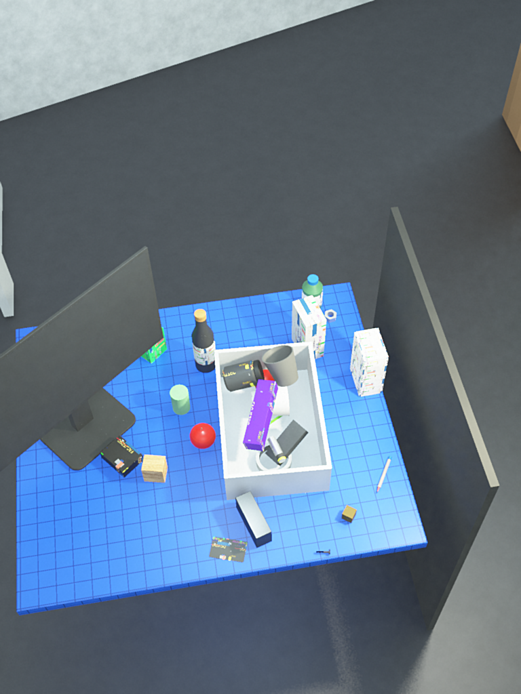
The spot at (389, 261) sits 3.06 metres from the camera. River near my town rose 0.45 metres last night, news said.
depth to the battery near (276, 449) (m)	2.71
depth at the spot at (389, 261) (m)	3.06
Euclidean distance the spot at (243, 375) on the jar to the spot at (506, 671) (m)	1.54
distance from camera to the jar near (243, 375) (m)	2.8
